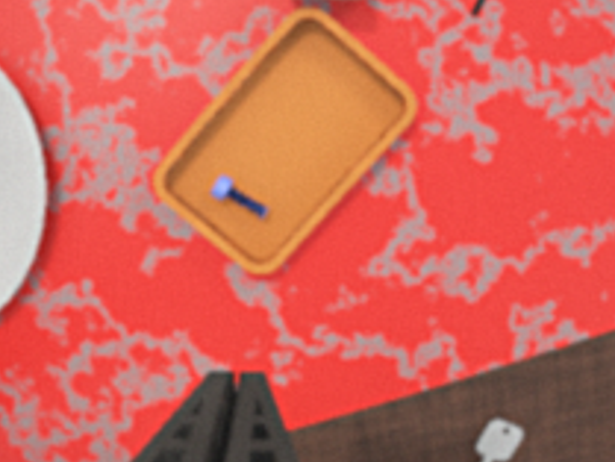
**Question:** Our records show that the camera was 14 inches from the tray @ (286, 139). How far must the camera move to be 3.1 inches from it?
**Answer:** Going by the figure you gave, it's 10.9 inches.

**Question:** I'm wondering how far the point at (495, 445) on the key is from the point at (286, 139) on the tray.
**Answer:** 9.1 inches

